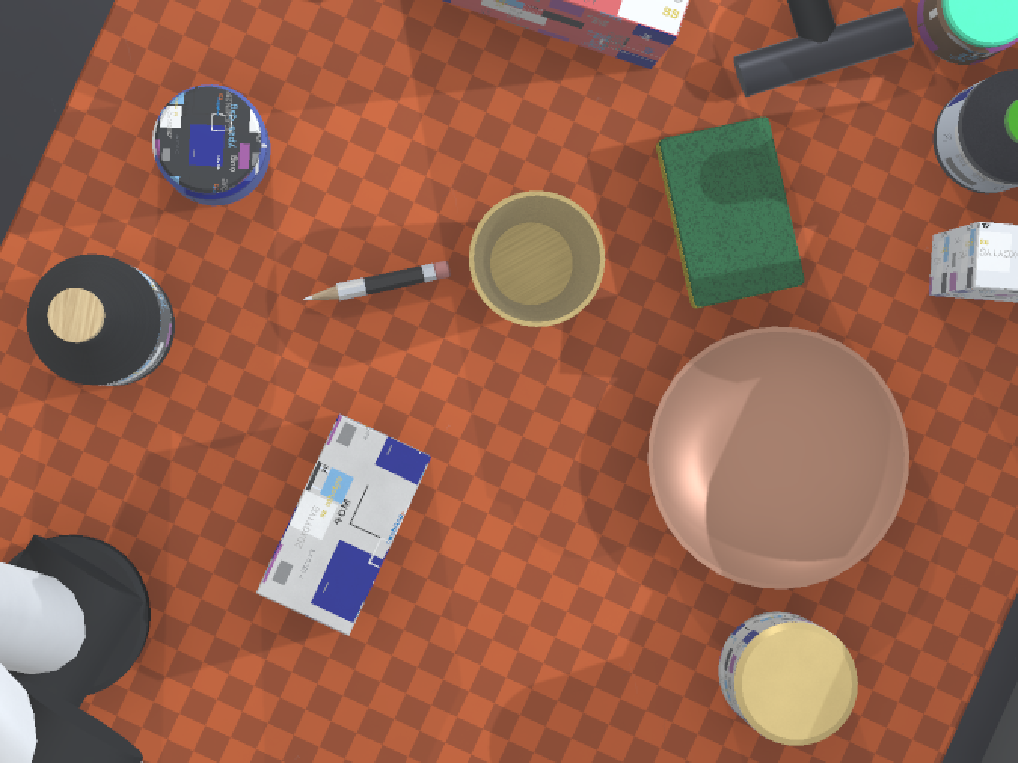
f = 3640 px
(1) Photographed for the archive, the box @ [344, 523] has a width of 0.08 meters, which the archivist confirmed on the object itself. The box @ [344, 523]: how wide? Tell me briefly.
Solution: The width of the box @ [344, 523] is 0.08 meters.
